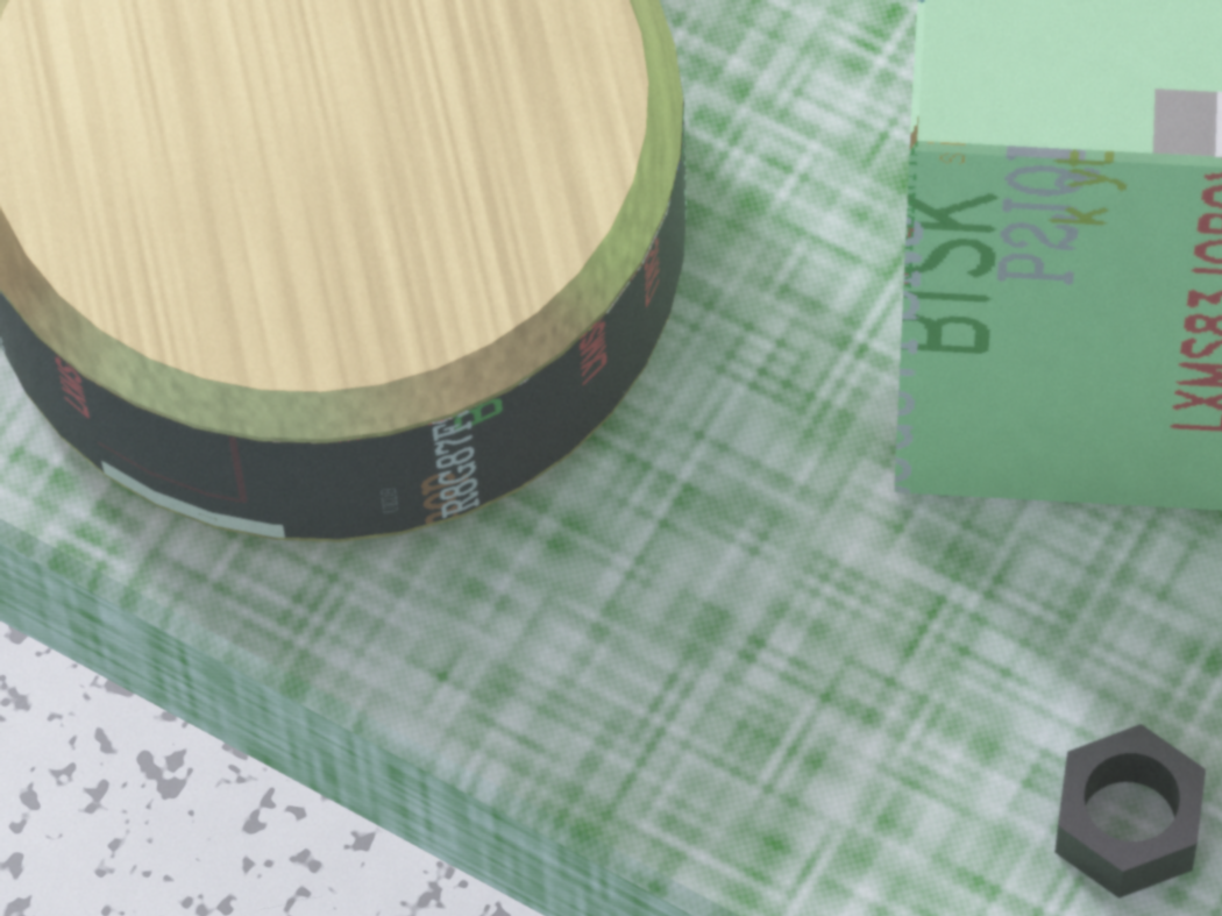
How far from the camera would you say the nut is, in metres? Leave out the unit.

0.678

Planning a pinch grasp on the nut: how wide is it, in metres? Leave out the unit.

0.016

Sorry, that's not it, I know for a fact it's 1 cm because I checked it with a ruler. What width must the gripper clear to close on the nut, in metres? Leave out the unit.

0.01

